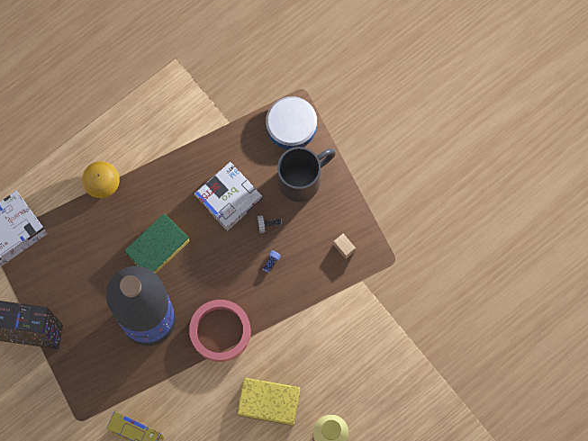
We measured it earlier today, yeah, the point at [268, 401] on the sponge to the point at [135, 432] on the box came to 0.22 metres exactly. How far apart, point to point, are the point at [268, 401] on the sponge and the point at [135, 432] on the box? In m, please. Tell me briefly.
I get 0.22 metres.
